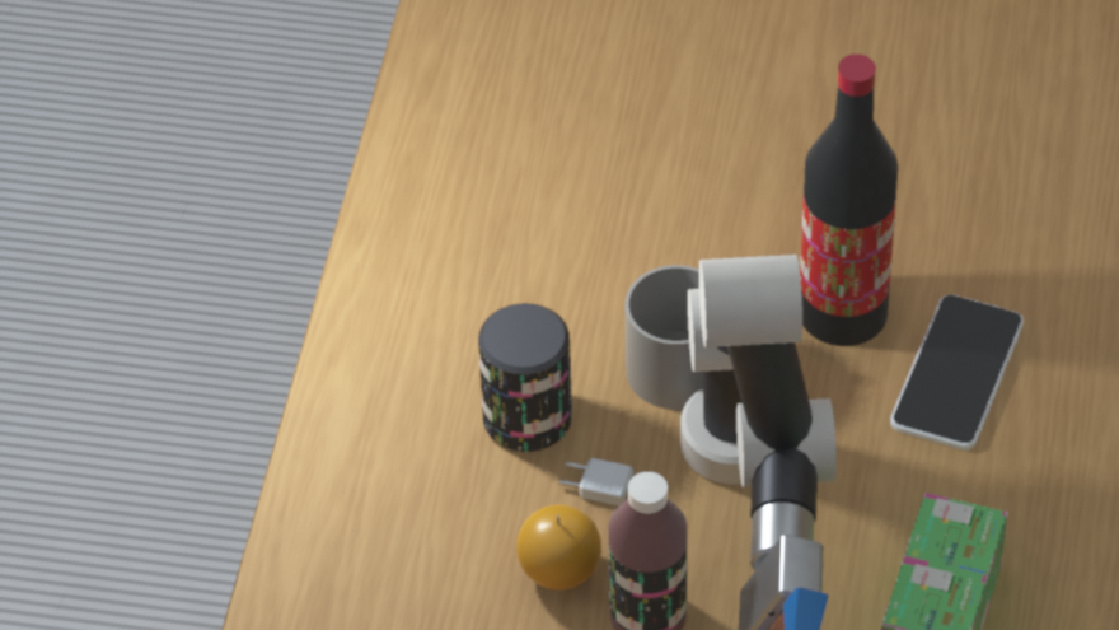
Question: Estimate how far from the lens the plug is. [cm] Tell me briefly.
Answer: Depth: 317 cm.

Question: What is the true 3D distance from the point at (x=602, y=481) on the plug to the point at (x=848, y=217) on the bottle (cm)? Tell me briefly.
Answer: My estimate is 29 cm.

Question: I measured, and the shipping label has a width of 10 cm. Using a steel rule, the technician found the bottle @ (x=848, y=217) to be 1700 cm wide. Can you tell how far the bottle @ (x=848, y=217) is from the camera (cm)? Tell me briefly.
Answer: 316 cm or so.

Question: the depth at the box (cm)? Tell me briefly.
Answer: 304 cm or so.

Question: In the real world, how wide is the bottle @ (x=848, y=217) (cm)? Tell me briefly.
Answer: It looks closer to 7 cm, so I'd double-check that 1700 cm.

